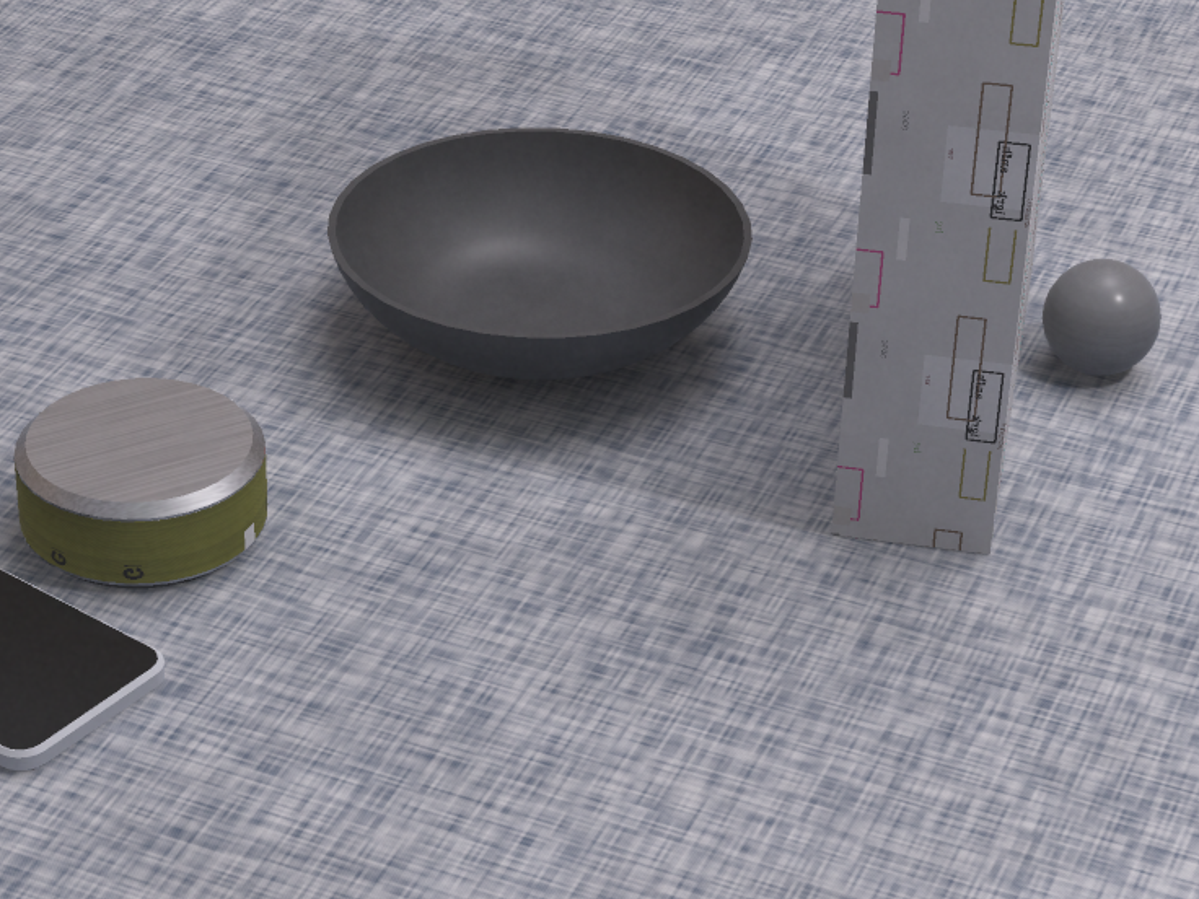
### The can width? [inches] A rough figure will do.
3 in or so.

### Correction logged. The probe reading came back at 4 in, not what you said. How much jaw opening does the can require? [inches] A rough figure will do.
It's 4 in.

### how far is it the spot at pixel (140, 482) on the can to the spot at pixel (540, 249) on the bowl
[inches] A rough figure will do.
12 in

